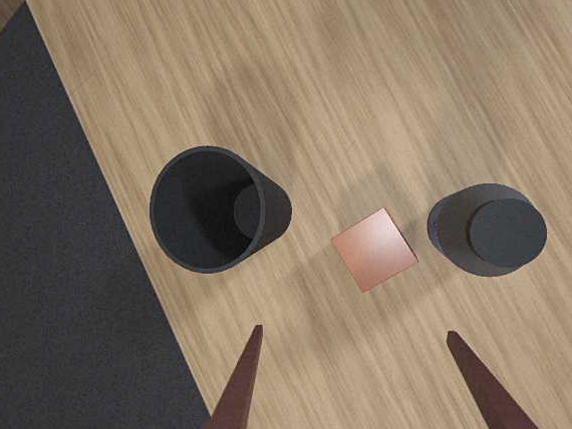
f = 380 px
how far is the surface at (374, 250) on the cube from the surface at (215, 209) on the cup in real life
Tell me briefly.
Estimated: 12.7 cm.
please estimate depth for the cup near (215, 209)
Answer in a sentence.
Its depth is about 30.1 cm.
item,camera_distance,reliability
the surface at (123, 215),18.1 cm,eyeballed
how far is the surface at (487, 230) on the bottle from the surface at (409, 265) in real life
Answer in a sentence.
It's about 8.9 cm.
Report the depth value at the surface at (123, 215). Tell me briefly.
Looks like 36.1 cm.
